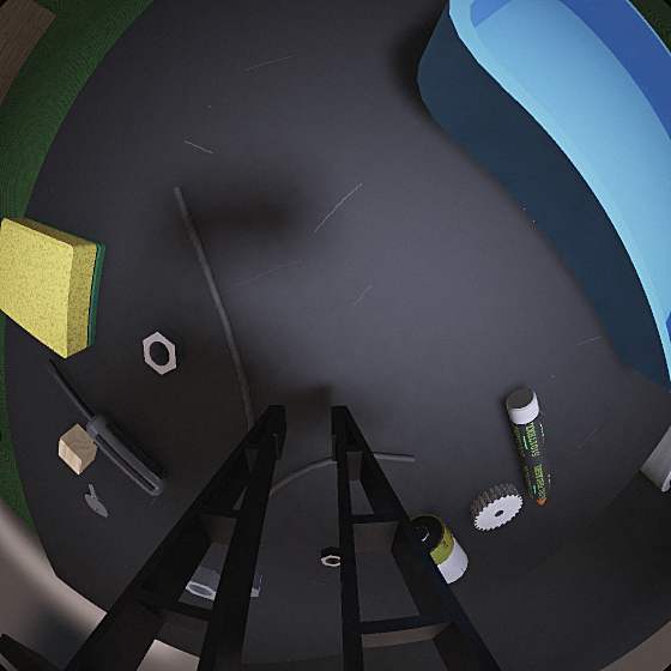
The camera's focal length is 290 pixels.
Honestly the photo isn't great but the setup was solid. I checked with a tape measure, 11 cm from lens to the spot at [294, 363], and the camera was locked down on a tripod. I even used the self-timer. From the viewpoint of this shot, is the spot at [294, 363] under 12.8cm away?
yes
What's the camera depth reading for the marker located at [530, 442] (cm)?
10.5cm
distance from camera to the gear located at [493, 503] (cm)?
12.2cm
